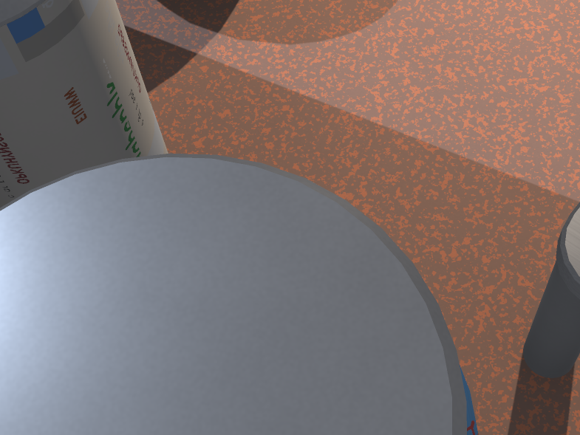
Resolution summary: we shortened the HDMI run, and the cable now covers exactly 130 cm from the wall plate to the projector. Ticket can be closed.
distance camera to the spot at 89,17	20.3 cm.
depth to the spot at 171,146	32.6 cm.
